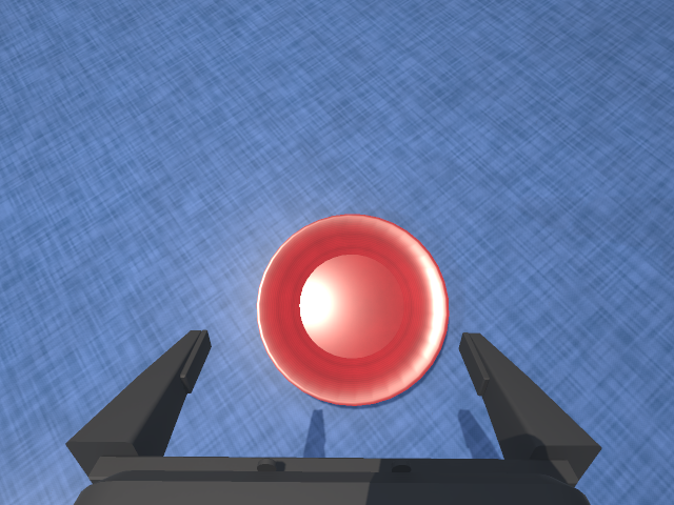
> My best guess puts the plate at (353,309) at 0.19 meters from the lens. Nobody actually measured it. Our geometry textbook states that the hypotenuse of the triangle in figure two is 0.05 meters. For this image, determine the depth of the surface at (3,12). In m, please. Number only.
0.5
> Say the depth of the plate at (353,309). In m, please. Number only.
0.33
